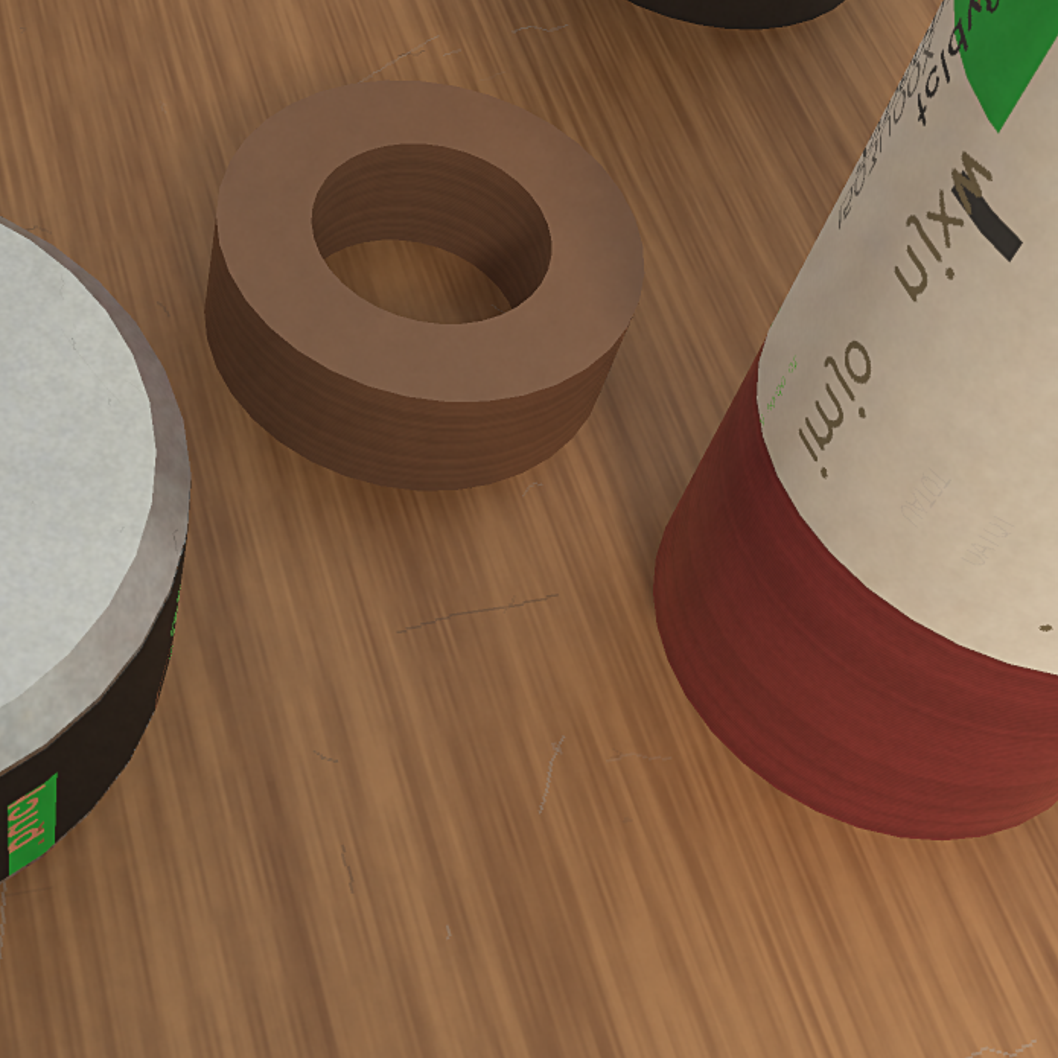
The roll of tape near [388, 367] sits 22.1 cm from the camera.
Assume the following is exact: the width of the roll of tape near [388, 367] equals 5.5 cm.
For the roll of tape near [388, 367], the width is 5.5 cm.
